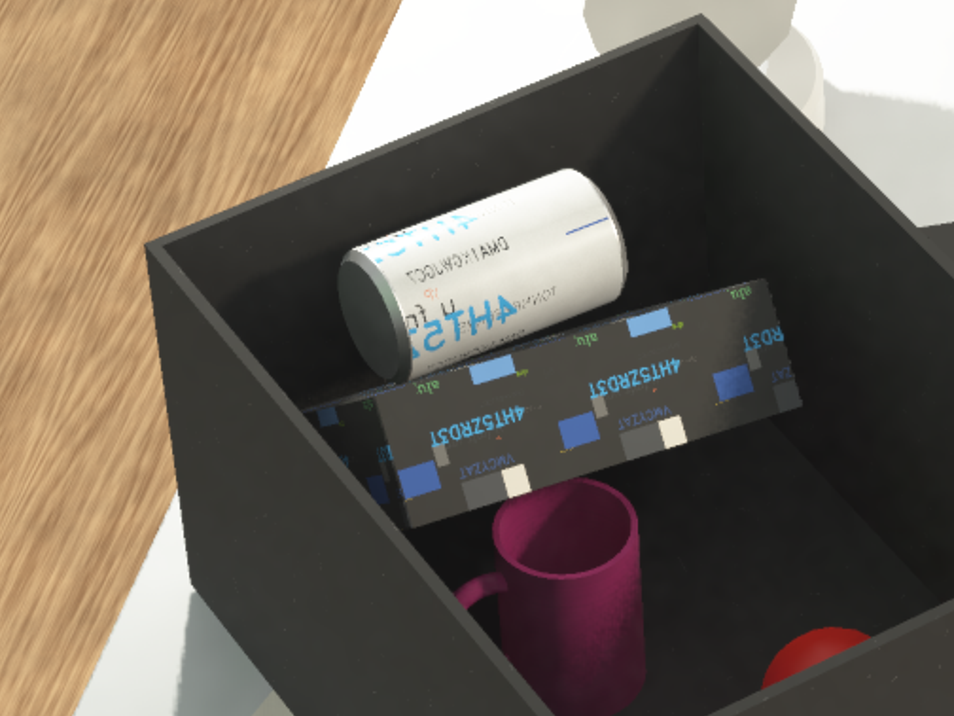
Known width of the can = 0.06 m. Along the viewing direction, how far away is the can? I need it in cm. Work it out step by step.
Real size ≈ 6.0 cm (as stated)
Opposite edges: (457, 210), (508, 341)
Apparent size = √((508 - 457)² + (341 - 210)²) = 141 px
Focal length ≈ 5240 px
Depth = focal length × real size / apparent size = 5240 × 6.0 / 141 = 223.0 cm
